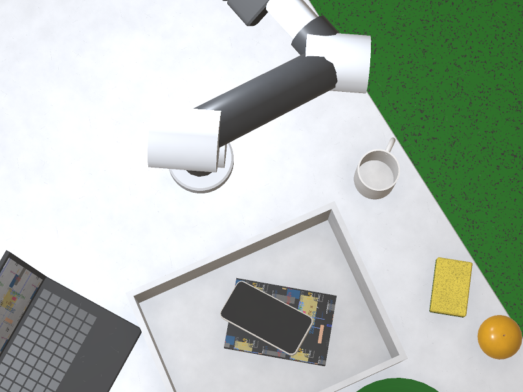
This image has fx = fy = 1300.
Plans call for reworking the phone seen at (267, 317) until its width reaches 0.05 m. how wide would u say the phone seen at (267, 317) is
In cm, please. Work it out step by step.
Distance ~ 230.1 cm
Opposite edges: (256, 336), (276, 299)
Apparent size = sqrt((276 - 256)**2 + (336 - 299)**2) = 42 px
True size = distance * apparent size / focal length = 230.1 * 42 / 1300 = 7.4 cm
